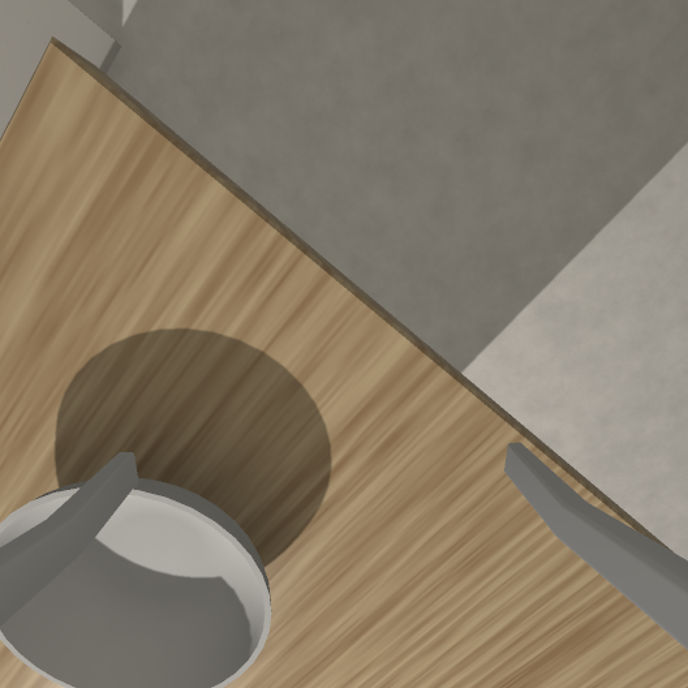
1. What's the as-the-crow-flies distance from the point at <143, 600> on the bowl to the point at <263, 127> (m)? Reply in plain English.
I get 0.717 m.
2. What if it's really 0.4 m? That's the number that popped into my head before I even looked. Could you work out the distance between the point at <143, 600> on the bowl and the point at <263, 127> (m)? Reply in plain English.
~0.717 m
